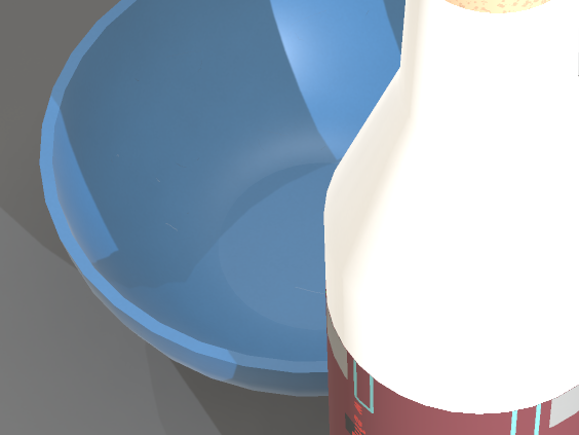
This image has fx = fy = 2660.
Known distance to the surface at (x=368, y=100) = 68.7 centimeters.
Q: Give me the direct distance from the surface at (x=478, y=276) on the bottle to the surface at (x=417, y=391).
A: 3.6 centimeters
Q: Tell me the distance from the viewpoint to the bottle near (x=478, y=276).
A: 47.9 centimeters
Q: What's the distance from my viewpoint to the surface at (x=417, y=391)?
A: 50.6 centimeters
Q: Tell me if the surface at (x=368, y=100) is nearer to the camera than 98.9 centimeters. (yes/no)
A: Yes
